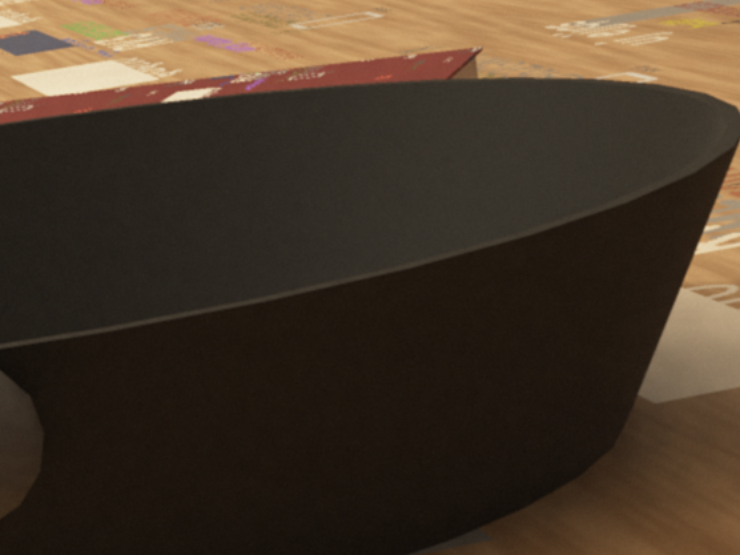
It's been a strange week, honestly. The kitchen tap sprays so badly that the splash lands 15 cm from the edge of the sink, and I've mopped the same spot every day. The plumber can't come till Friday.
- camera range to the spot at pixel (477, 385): 44.1 cm
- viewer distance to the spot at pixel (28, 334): 61.8 cm
